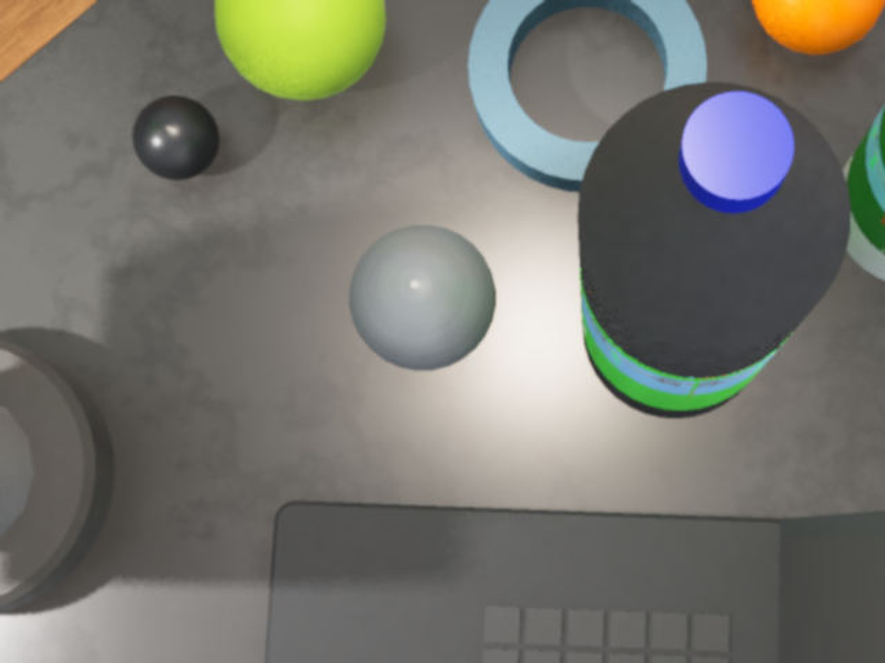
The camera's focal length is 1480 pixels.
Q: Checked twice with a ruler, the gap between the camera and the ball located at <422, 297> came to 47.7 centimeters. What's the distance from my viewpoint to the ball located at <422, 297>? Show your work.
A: Depth ≈ 47.7 cm (from the question)
No estimate is needed, so the answer is 47.7 cm.
